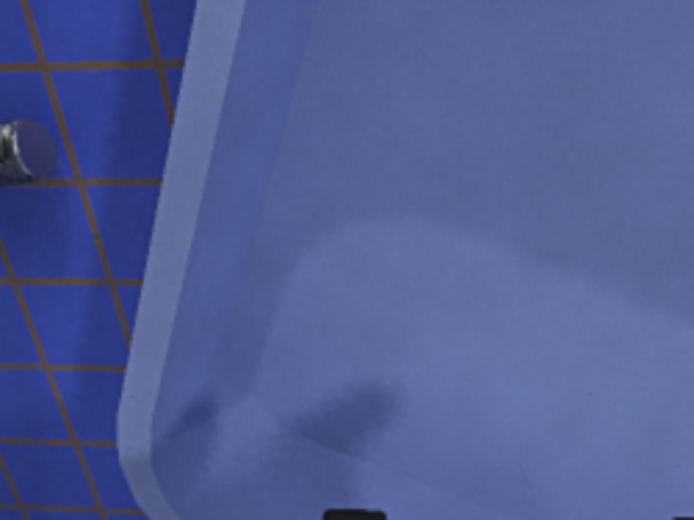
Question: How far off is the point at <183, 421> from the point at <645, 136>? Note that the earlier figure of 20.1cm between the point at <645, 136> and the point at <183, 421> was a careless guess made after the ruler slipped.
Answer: 14.1cm

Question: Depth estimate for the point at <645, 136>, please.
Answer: 18.6cm

